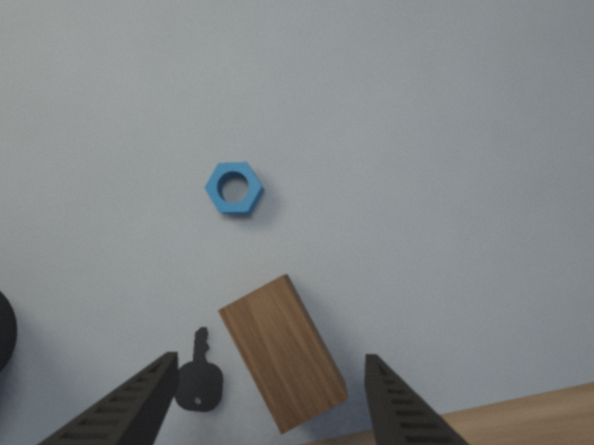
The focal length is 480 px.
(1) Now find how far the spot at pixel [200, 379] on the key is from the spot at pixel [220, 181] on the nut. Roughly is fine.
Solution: 10 centimetres
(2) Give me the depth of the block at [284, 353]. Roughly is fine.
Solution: 22 centimetres
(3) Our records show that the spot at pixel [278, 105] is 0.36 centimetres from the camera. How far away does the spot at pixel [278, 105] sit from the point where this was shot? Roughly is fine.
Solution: 0.36 centimetres can't be right. It looks like about 26 centimetres.
